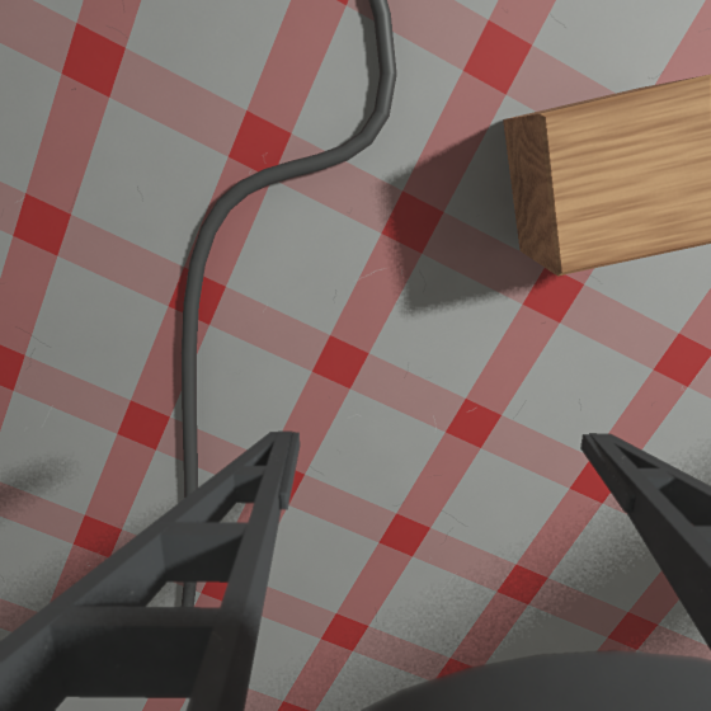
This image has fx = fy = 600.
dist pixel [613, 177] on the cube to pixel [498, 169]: 0.051 m
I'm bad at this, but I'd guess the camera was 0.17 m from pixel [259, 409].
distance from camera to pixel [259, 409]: 0.241 m
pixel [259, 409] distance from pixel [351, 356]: 0.043 m
